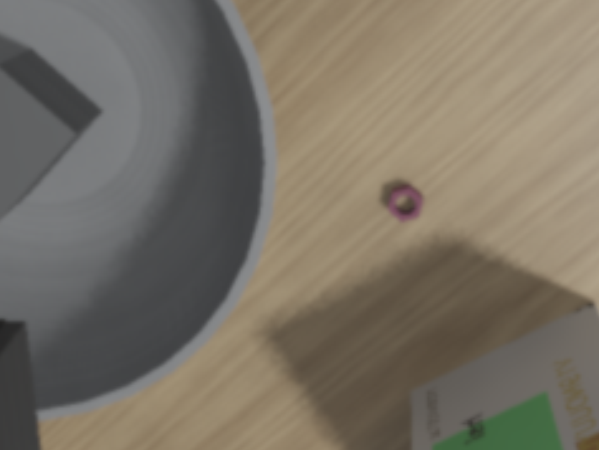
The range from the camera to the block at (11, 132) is 0.263 m.
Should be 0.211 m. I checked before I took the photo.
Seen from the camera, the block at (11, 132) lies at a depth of 0.211 m.
